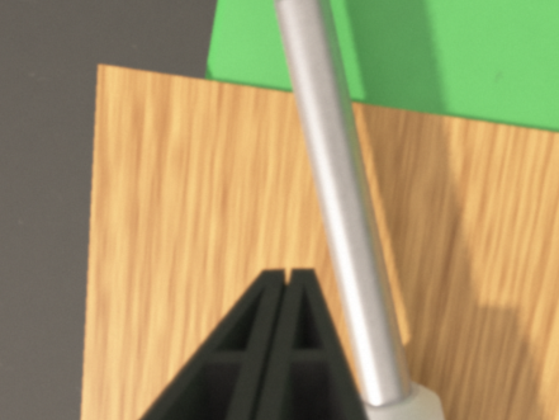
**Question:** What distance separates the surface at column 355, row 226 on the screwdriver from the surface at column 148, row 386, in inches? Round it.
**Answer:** 2 inches

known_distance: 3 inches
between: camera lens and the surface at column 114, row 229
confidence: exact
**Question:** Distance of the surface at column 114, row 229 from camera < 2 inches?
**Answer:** no

